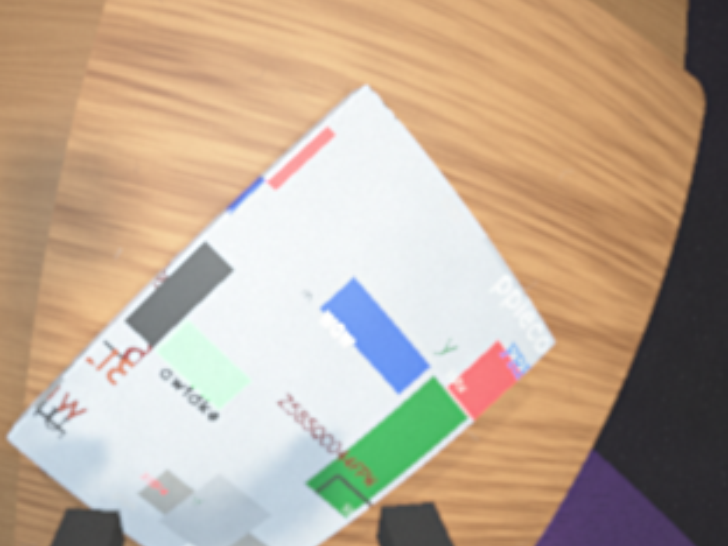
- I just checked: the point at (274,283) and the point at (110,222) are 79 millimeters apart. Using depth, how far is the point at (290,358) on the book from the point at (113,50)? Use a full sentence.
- The distance from the point at (290,358) on the book to the point at (113,50) is 158 millimeters.
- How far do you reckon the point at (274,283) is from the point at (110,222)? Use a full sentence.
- The Euclidean distance from the point at (274,283) to the point at (110,222) measures 79 millimeters.
